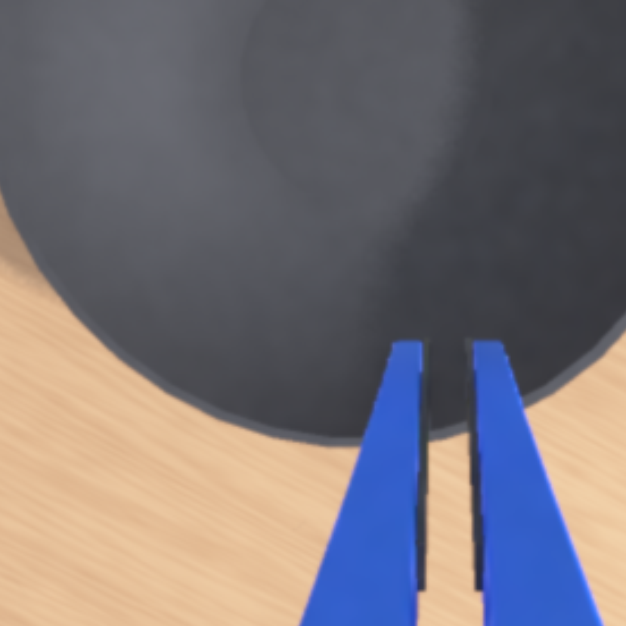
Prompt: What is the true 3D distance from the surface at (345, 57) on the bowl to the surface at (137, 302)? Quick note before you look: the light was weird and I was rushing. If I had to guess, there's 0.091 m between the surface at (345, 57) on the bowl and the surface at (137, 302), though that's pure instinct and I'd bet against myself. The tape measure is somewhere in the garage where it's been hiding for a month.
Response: 0.084 m.

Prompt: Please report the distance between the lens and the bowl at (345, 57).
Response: 0.237 m.

